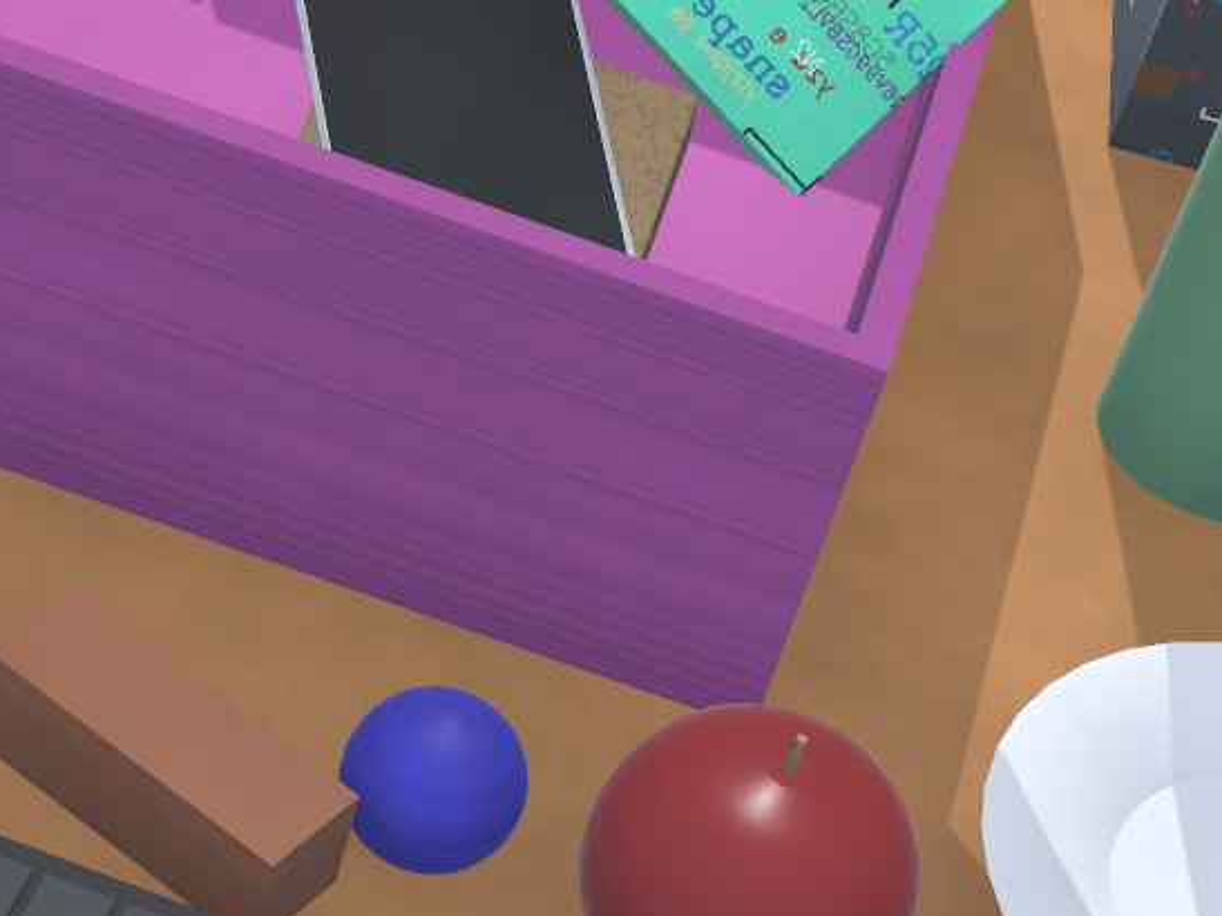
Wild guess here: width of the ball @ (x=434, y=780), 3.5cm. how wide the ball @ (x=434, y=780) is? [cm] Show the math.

Distance from the camera ≈ 81.9 cm
Edges: (340, 780), (526, 780)
Span in pixels = 526 − 340 = 186 px
Focal length ≈ 3660 px
True span = distance from the camera × span in pixels ÷ focal length = 81.9 × 186 ÷ 3660 = 4.2 cm
